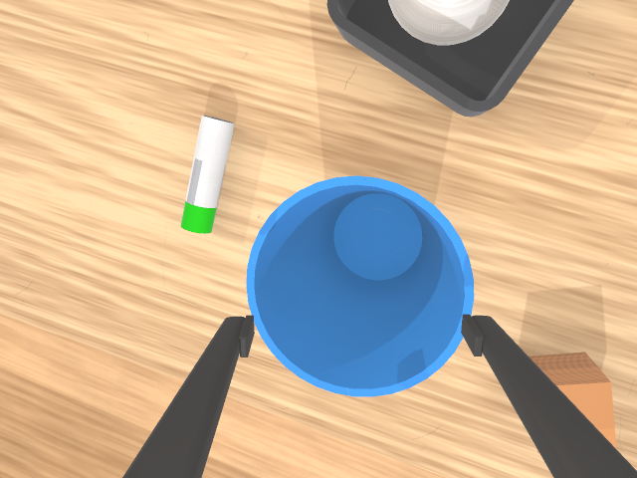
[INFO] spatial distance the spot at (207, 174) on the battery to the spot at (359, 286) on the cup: 10.4 centimetres.
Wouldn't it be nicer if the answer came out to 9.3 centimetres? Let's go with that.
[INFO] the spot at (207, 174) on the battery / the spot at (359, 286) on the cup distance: 10.4 centimetres.
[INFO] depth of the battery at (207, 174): 26.8 centimetres.
